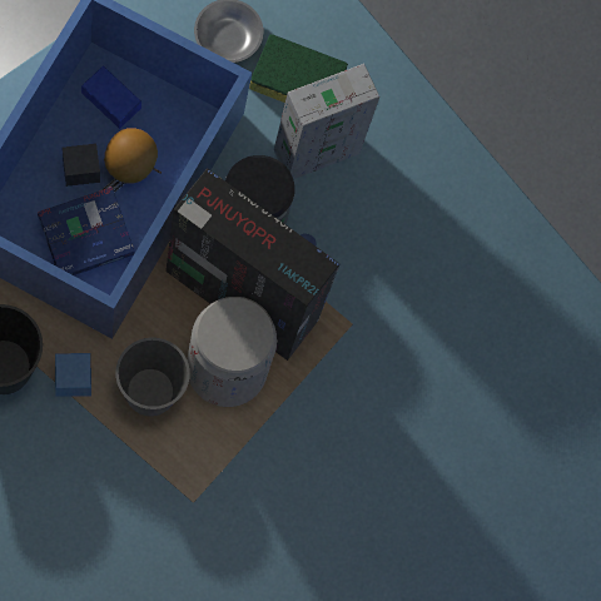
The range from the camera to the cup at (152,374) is 232cm.
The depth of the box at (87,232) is 233cm.
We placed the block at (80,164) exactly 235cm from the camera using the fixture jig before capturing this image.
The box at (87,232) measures 8cm across.
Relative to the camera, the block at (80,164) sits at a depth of 235cm.
